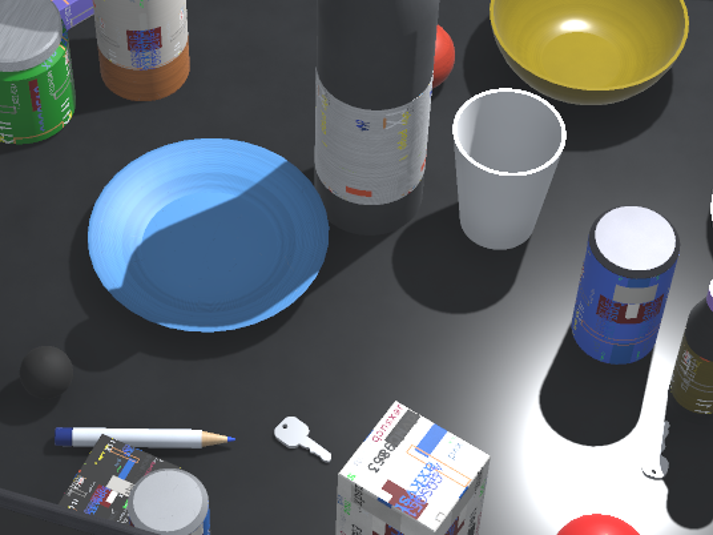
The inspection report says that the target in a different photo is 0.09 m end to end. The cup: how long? Around 0.13 m long.
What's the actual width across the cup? 0.08 m wide.
